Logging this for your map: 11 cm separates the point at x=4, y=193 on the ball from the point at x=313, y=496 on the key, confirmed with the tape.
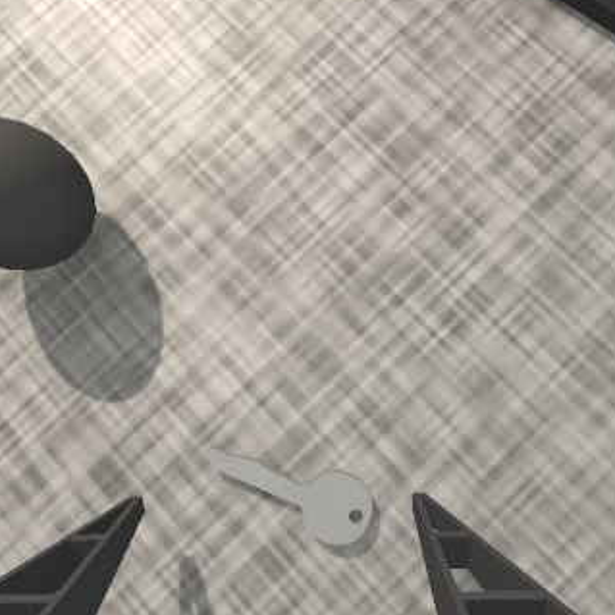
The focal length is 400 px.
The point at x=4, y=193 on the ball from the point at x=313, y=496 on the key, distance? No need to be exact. 11 cm.
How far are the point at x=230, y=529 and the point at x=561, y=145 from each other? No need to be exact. 16 cm.
